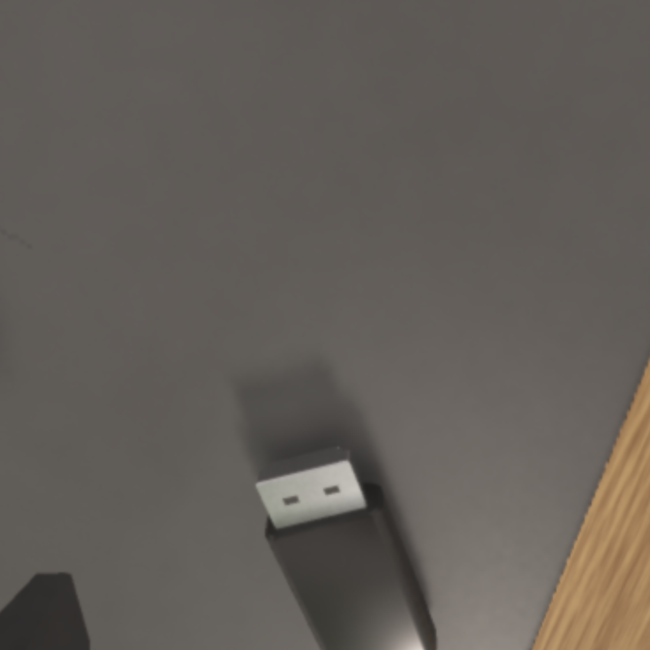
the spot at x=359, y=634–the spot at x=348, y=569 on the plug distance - 1.4 cm
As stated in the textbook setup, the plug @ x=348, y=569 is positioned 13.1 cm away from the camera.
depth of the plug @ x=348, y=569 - 13.1 cm
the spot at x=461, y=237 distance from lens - 11.2 cm
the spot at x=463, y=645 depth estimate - 15 cm
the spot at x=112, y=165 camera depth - 10.9 cm
